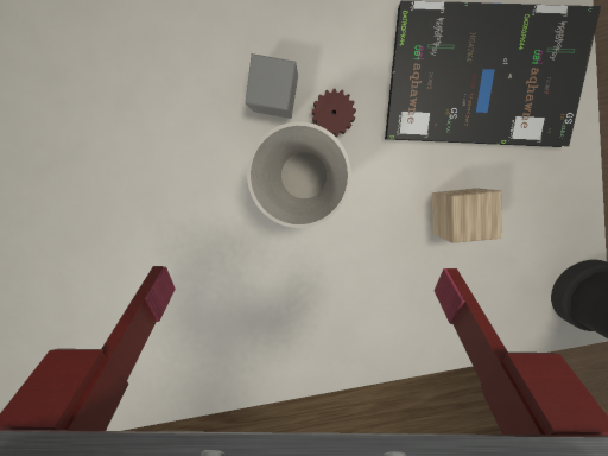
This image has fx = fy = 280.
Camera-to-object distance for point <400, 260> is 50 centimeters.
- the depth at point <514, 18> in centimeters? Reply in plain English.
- Measured from the camera, point <514, 18> is 40.6 centimeters away.
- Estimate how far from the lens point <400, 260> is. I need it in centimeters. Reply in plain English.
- Point <400, 260> sits 50 centimeters from the camera.
